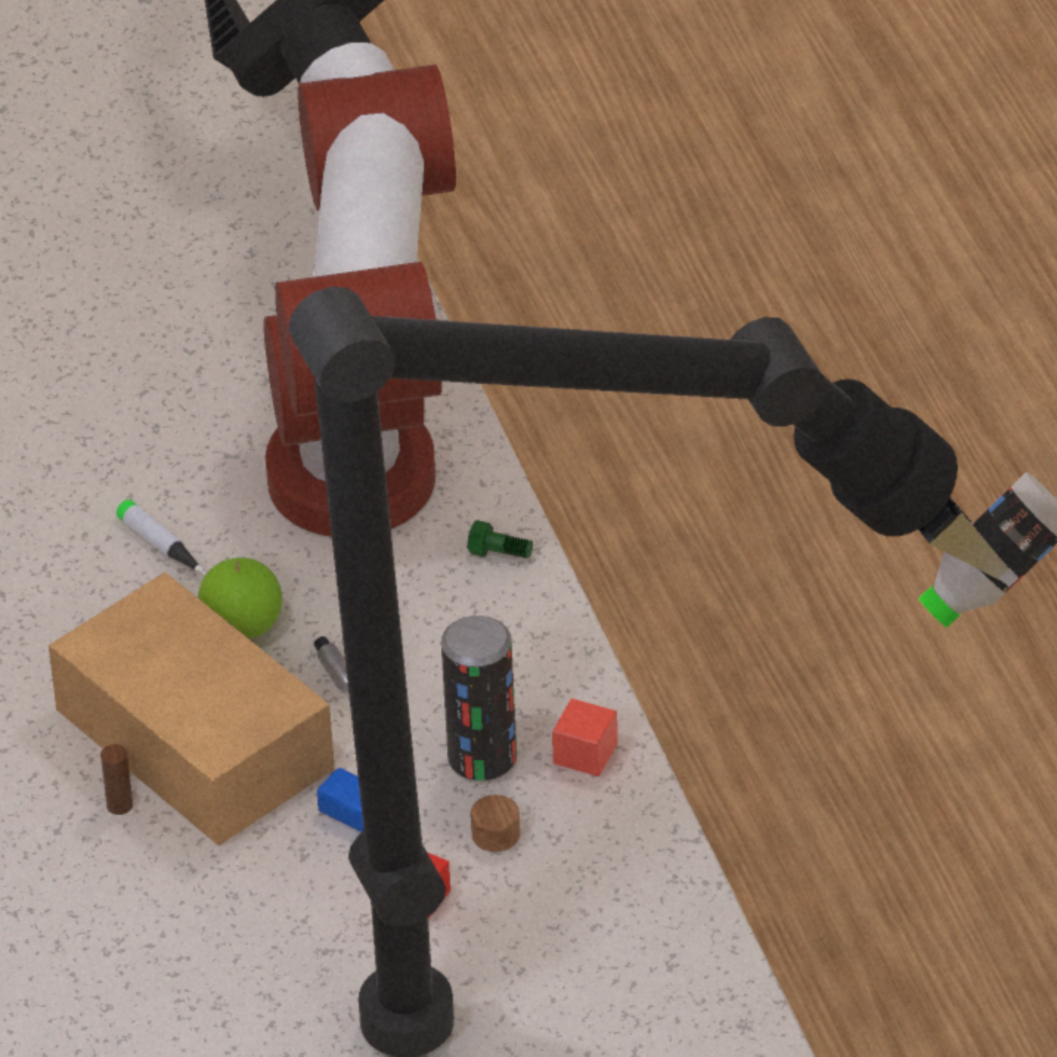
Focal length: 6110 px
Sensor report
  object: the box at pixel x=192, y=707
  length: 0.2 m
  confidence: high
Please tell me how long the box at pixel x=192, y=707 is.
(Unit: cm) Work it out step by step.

Physical span ≈ 20.0 cm (from the question)
No estimate is needed, so the answer is 20.0 cm.
